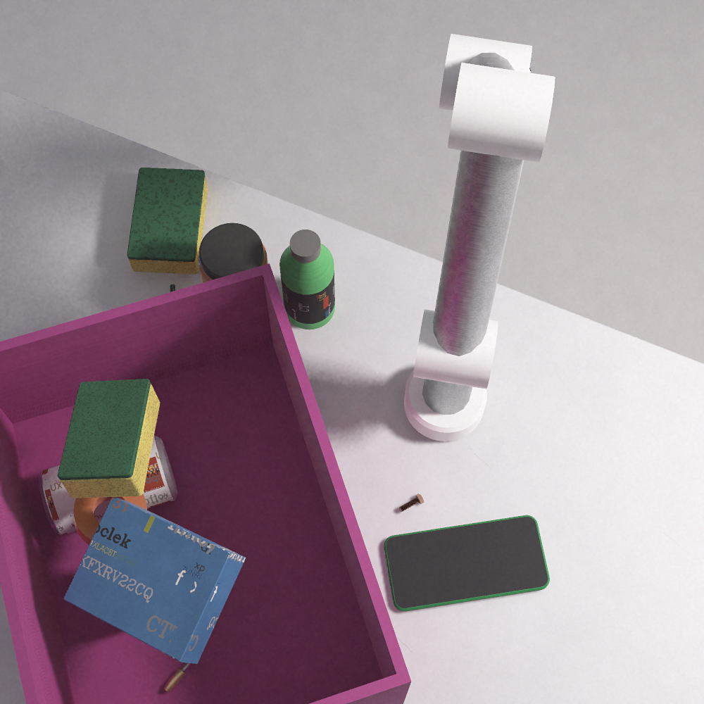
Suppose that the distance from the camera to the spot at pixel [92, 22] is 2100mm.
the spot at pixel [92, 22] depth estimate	2100mm.
